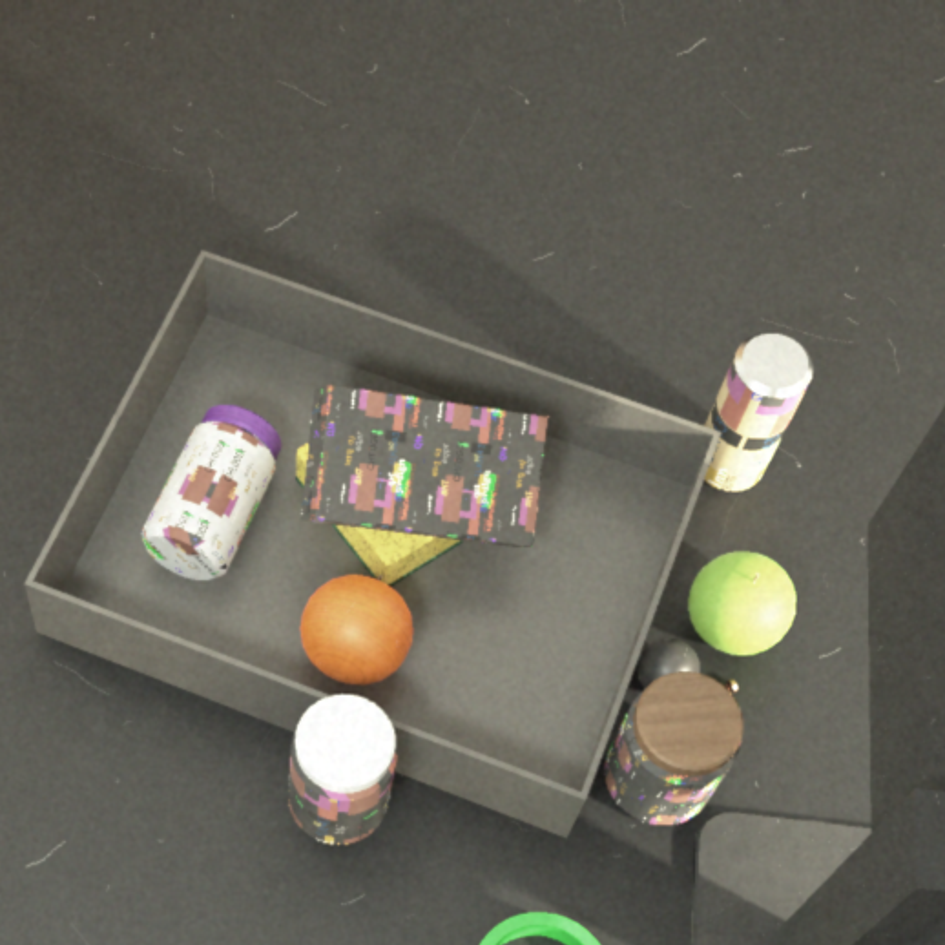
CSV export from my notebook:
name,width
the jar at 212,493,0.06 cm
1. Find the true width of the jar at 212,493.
0.06 cm can't be right. It looks like about 0.06 meters.
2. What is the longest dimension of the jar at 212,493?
Roughly 0.13 meters at its longest.
